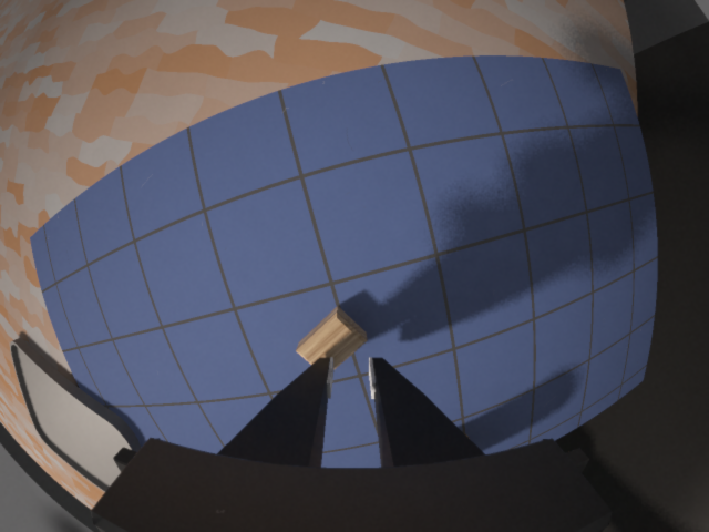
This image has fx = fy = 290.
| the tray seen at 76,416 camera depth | 14.8 cm |
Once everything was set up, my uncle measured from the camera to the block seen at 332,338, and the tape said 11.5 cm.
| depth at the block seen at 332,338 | 11.5 cm |
